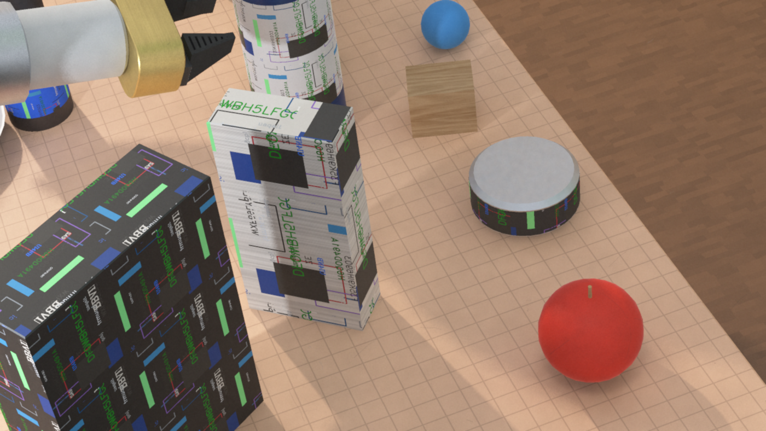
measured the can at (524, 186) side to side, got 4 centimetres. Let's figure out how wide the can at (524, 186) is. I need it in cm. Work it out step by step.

Real size = 4.0 cm (from the question)
Answer: 4.0 cm
